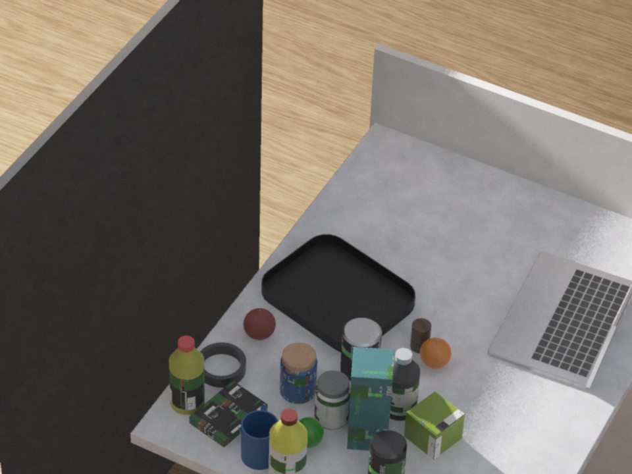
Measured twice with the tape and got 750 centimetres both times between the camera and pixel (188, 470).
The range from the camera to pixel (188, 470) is 750 centimetres.
